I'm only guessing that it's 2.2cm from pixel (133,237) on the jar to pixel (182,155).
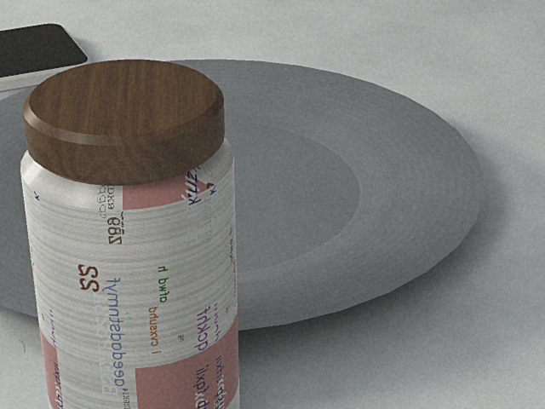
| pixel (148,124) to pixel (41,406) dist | 13.2cm |
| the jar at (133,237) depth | 32.6cm |
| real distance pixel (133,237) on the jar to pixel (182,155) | 2.6cm |
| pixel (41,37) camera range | 68.2cm |
